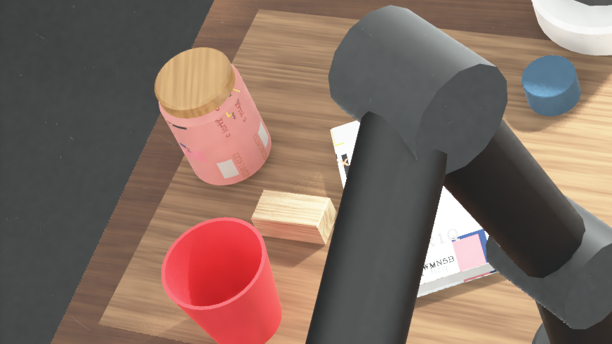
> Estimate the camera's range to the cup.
around 1.38 m
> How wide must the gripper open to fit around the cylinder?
around 0.04 m
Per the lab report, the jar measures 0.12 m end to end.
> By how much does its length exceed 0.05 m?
0.07 m
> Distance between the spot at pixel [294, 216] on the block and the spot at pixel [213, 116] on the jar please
around 0.1 m
